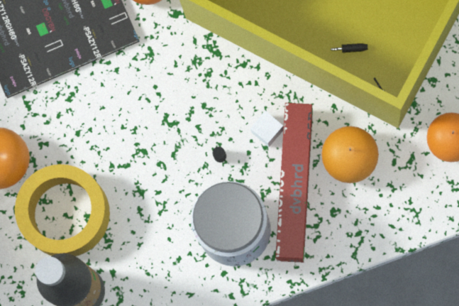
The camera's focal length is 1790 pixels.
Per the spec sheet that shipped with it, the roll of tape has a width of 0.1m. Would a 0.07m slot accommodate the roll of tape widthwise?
no
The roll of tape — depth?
1.89m
